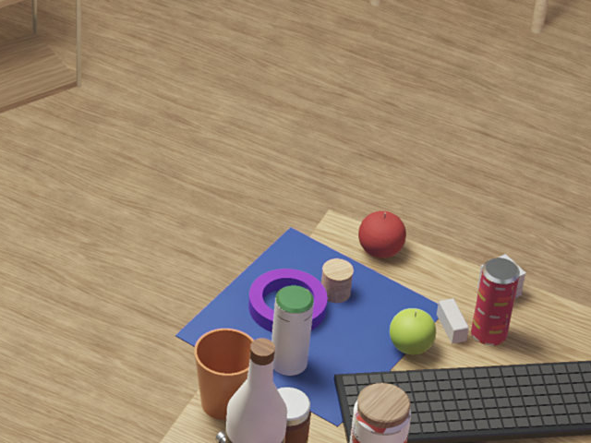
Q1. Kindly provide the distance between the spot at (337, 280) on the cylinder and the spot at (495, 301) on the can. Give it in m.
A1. 0.23 metres

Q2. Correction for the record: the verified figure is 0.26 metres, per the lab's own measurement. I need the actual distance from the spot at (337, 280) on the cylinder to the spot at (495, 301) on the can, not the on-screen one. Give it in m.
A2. 0.26 metres

